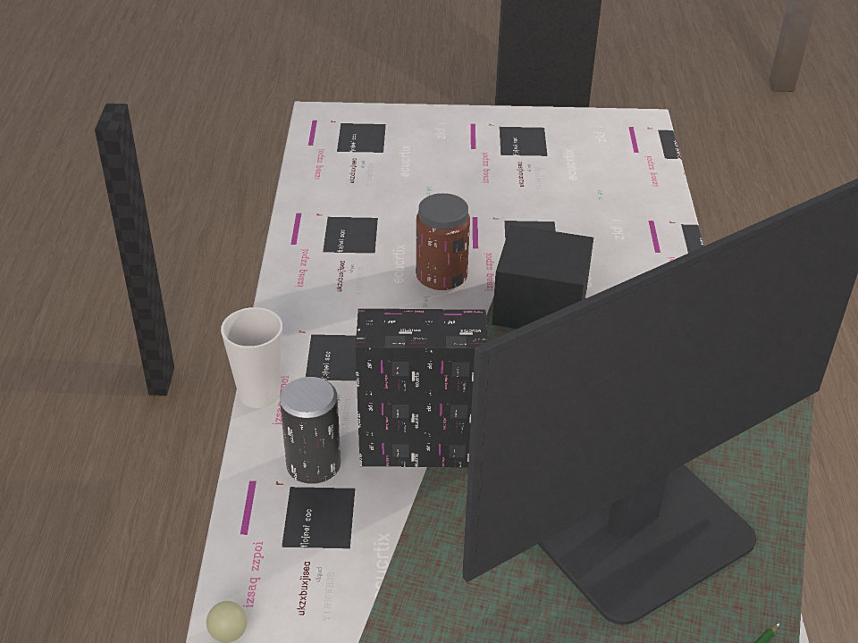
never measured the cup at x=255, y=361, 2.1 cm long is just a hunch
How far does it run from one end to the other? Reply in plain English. Somewhere around 12.7 cm.
